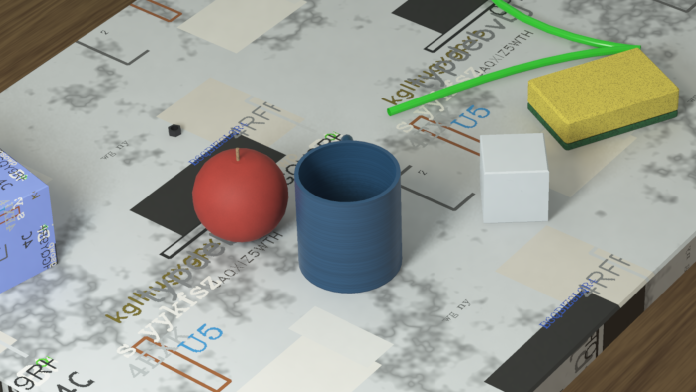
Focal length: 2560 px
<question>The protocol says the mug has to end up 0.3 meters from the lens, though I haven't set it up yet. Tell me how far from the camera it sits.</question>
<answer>1.81 meters.</answer>
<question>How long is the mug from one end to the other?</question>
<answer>Roughly 0.12 meters.</answer>
